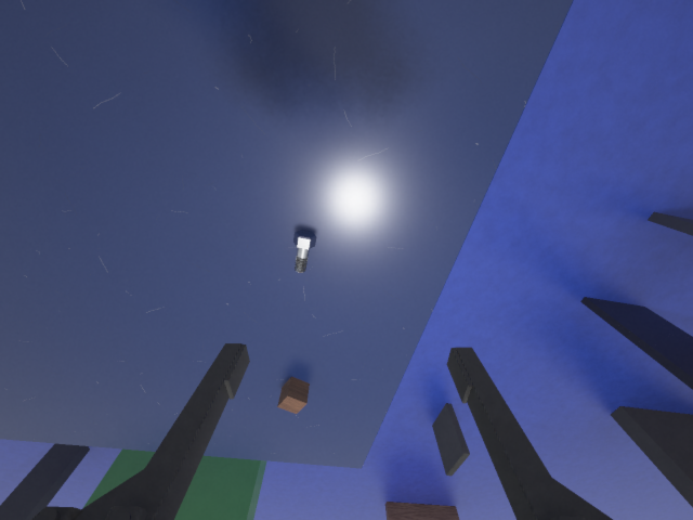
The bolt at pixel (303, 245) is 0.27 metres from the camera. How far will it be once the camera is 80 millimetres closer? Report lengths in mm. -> 190 millimetres
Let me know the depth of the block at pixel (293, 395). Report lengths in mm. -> ~383 millimetres
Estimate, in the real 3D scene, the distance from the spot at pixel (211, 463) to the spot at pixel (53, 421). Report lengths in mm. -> ~848 millimetres
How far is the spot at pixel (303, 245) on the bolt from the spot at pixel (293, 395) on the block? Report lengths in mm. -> ~248 millimetres
